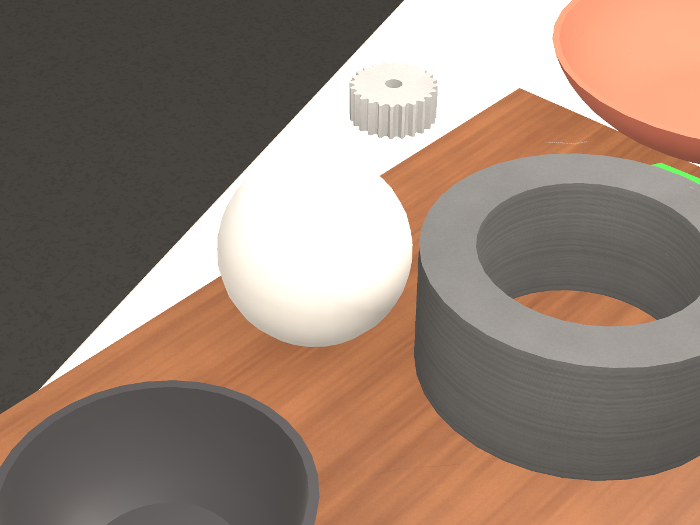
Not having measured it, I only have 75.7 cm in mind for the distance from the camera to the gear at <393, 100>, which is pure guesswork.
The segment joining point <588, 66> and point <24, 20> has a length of 208.8 cm.
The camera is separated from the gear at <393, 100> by 57.6 cm.
